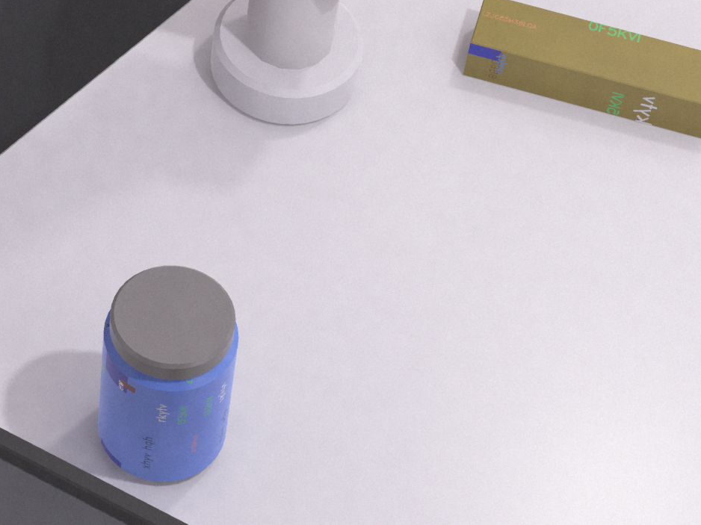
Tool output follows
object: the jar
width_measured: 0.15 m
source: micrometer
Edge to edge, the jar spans 0.15 m.
